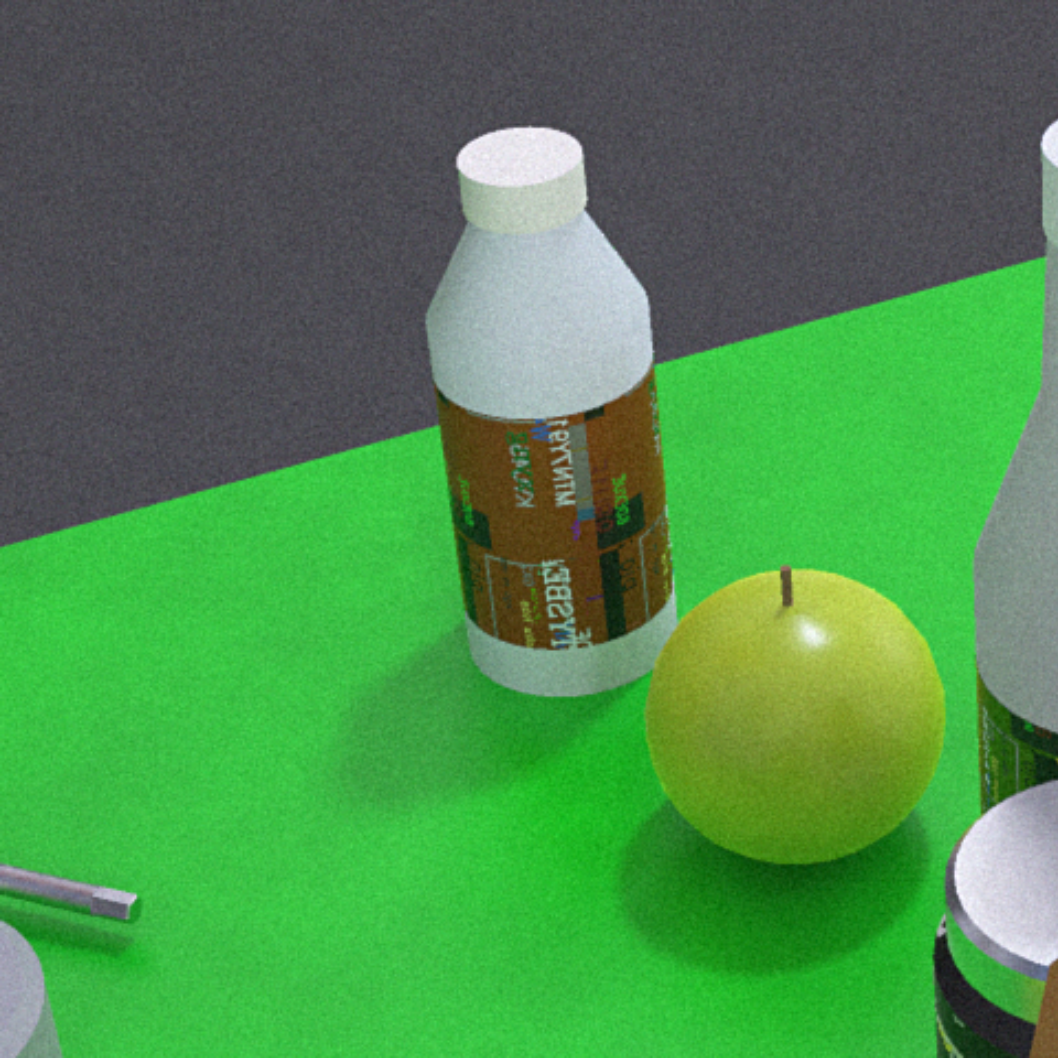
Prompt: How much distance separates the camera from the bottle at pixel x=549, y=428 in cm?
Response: about 83.3 cm

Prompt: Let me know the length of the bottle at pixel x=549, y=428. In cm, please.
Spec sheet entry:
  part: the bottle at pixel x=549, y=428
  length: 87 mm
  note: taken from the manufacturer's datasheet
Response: 8.7 cm

